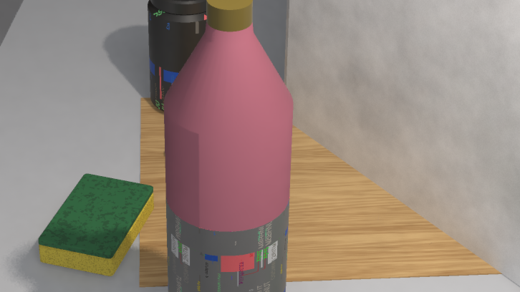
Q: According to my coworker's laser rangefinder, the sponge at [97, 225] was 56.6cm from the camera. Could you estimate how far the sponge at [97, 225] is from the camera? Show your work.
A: Depth ≈ 56.6 cm (as stated)
So the depth is 56.6 cm.
